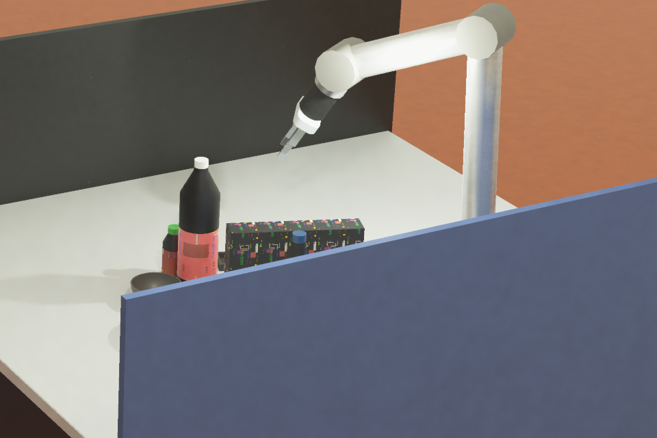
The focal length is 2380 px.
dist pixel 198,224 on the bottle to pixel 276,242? Roughly 0.18 m.
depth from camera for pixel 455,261 Roughly 4.74 m.
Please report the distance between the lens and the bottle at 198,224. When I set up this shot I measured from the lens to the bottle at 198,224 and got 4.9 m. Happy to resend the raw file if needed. 4.9 m.
